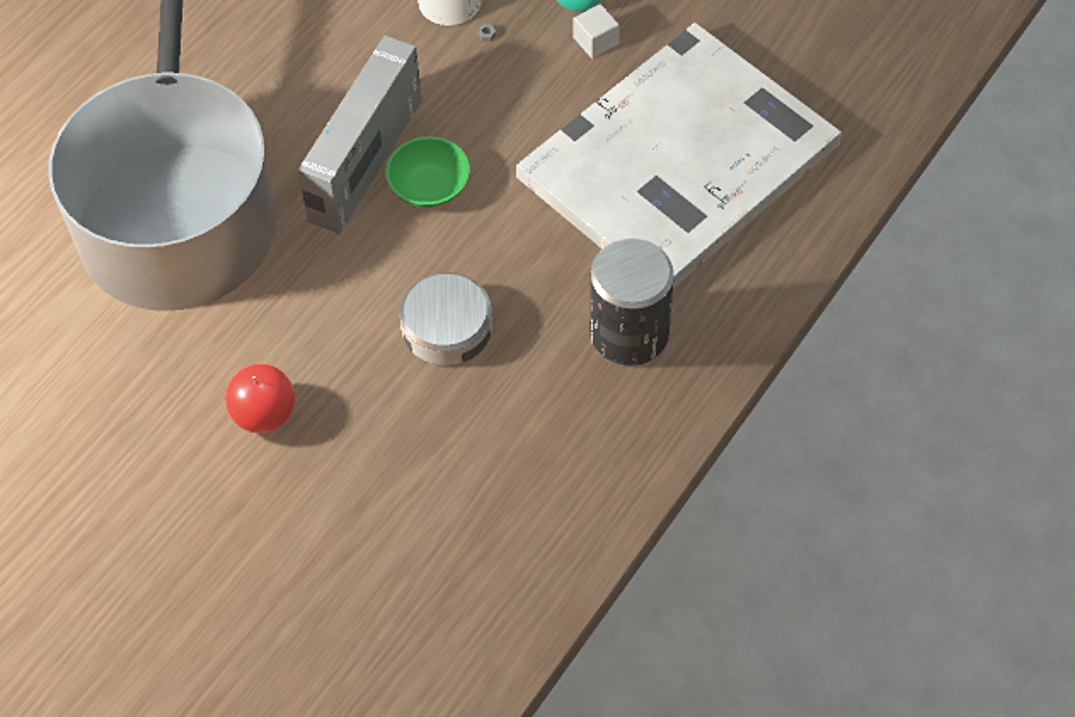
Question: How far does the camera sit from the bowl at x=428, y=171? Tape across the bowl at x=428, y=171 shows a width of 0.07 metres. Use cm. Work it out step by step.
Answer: Real size = 7.0 cm (as stated)
Opposite edges: (387, 172), (467, 172)
Apparent size = 467 - 387 = 80 px
Focal length: about 1980 px
Distance from the camera = focal length * real size / apparent size = 1980 * 7.0 / 80 = 173.2 cm
